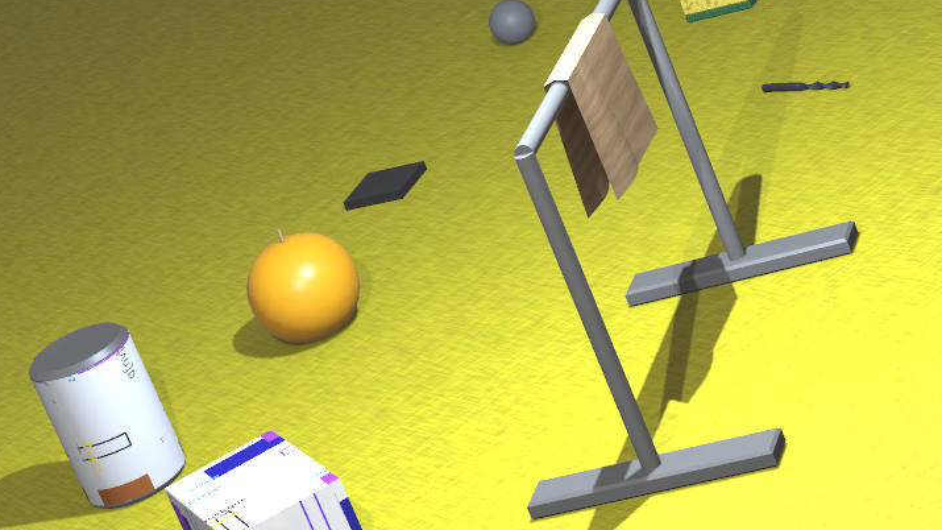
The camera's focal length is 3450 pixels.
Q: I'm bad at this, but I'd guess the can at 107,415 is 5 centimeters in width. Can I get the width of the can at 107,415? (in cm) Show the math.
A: Distance ≈ 236.1 cm
Edge pixels: (59, 438), (156, 393)
Size in pixels = √((156 − 59)² + (438 − 393)²) = 107 px
Actual size = distance × size in pixels / focal length = 236.1 × 107 / 3450 = 7.3 cm
